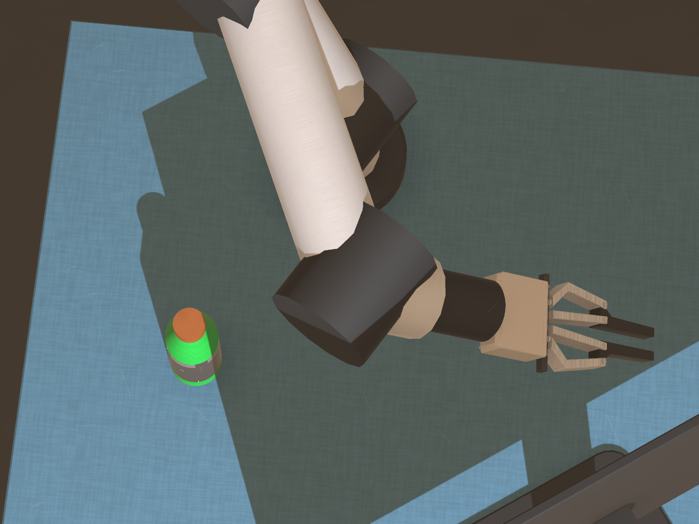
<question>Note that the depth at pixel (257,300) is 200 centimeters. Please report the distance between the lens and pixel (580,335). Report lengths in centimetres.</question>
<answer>About 187 centimeters</answer>
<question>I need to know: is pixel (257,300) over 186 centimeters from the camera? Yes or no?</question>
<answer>Yes</answer>
